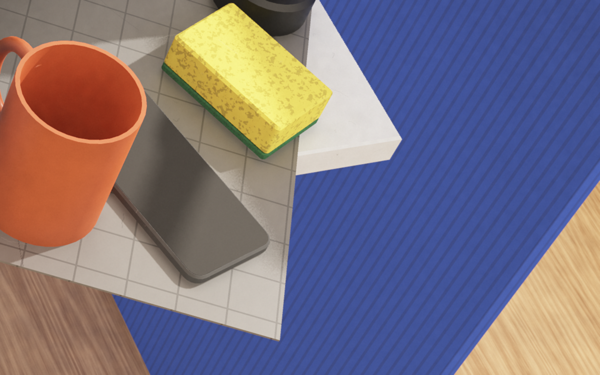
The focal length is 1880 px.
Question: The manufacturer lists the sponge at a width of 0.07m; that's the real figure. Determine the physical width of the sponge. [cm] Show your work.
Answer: Actual size ≈ 7.0 cm (from the question)
So the width is 7.0 cm.
